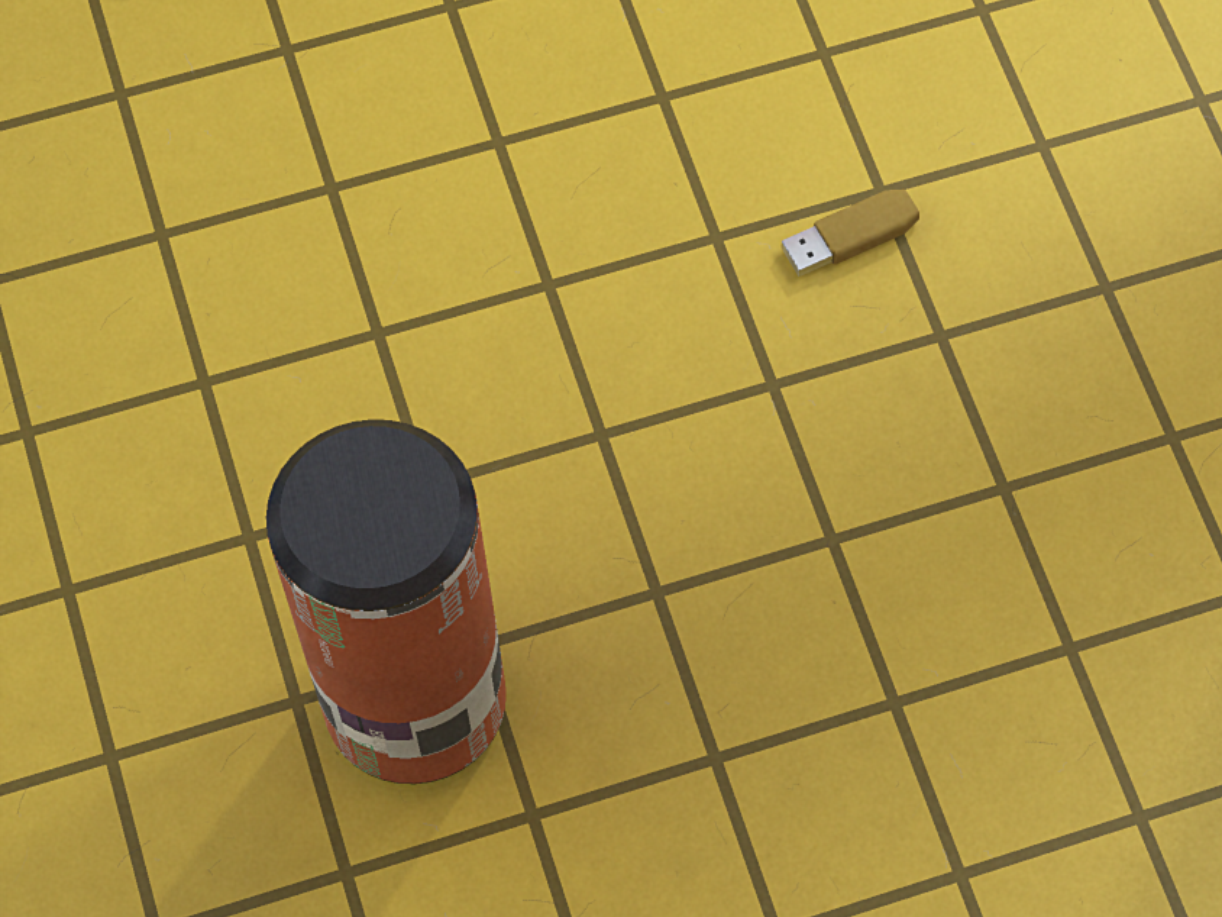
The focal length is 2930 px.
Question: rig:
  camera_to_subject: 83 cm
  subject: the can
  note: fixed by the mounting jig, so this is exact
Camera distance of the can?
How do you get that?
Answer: Depth = 83.0 cm (from the question)
Answer: 83.0 cm
